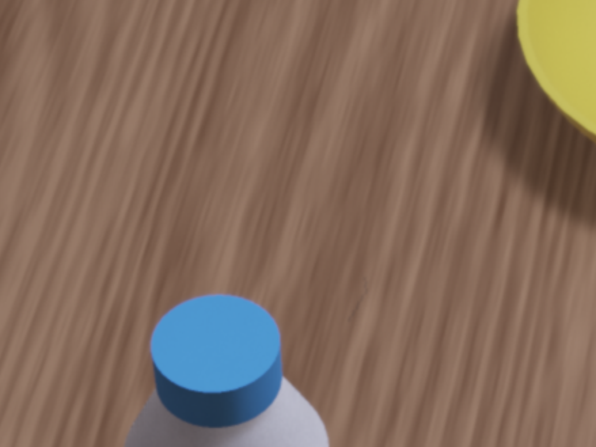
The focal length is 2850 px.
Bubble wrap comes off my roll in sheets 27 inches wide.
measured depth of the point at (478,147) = 35 inches
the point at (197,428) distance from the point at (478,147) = 10 inches
